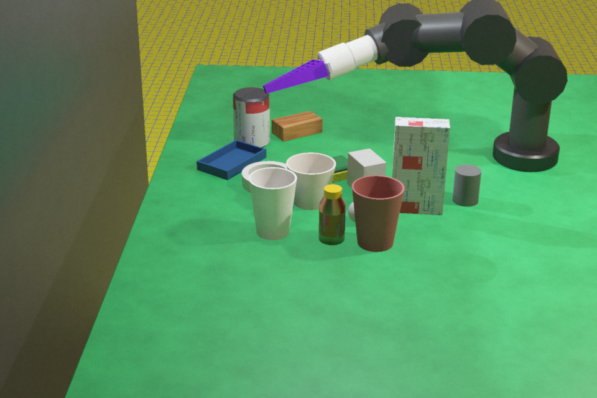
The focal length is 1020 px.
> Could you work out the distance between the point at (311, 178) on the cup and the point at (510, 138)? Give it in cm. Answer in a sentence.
The vector from the point at (311, 178) on the cup to the point at (510, 138) has a length of 46 cm.
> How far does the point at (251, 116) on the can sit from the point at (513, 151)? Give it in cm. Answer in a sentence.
Going straight from the point at (251, 116) on the can to the point at (513, 151) covers 52 cm.
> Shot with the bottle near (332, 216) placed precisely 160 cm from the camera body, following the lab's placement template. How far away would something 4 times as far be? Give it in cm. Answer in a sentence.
That would be 640 cm.
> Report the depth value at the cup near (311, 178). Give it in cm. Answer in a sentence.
The depth of the cup near (311, 178) is 169 cm.
